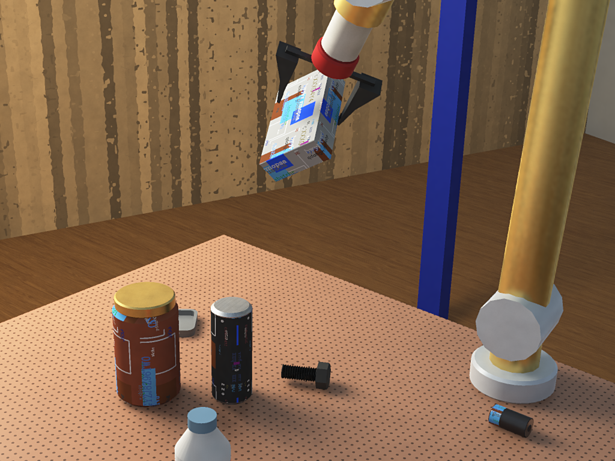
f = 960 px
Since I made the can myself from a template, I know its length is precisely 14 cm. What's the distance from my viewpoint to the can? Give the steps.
Physical size: about 14.0 cm (given)
Endpoints: (231, 296), (231, 404)
Apparent size = 404 - 296 = 108 px
Depth = focal length * physical size / apparent size = 960 * 14.0 / 108 = 124.4 cm
